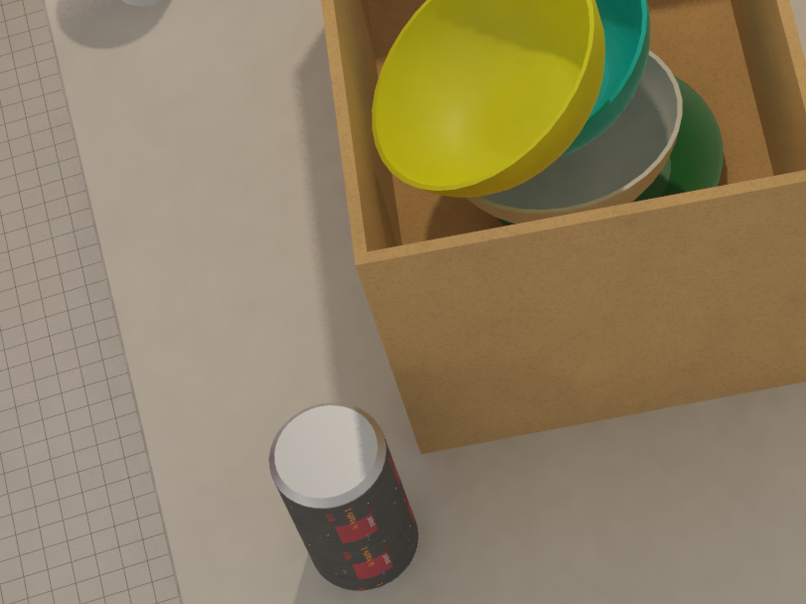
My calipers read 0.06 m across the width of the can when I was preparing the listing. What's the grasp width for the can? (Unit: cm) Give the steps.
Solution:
Actual size = 6.0 cm (your figure)
No estimate is needed, so the answer is 6.0 cm.
